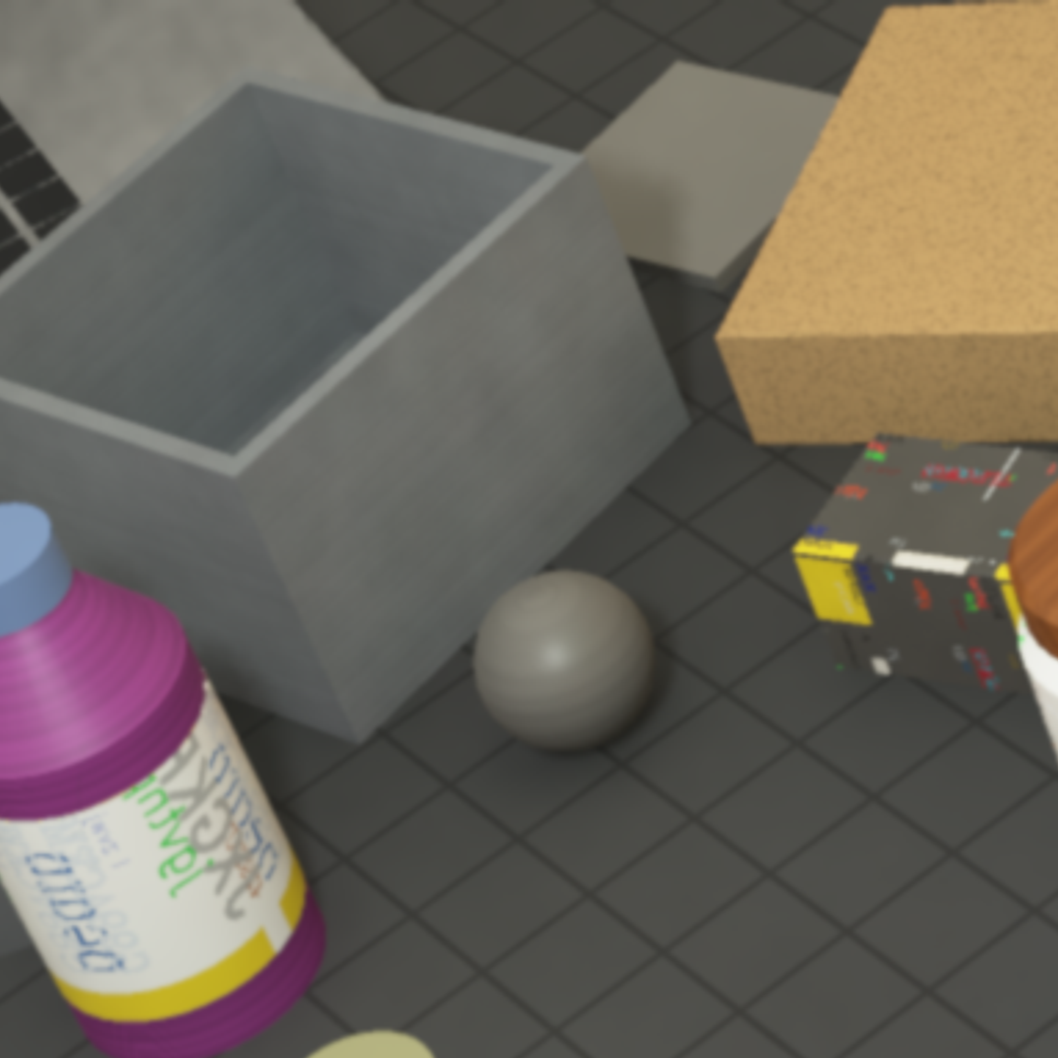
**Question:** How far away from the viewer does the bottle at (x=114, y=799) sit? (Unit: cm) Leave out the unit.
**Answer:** 114.6

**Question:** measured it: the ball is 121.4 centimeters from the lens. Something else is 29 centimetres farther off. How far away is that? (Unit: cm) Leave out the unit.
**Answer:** 150.4

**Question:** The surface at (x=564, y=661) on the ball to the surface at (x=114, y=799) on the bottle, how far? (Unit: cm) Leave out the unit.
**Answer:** 11.8

